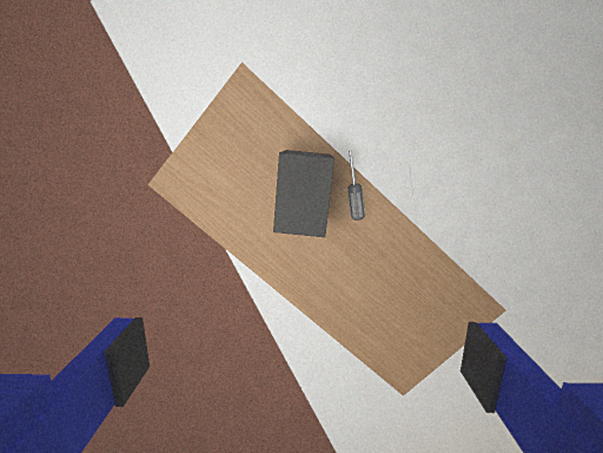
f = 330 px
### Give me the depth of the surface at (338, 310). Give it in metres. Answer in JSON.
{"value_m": 0.495}

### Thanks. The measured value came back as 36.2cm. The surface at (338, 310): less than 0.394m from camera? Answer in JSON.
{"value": true}

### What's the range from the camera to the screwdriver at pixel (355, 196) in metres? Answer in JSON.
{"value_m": 0.316}

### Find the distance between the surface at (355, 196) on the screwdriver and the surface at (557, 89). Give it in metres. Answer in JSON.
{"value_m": 0.205}

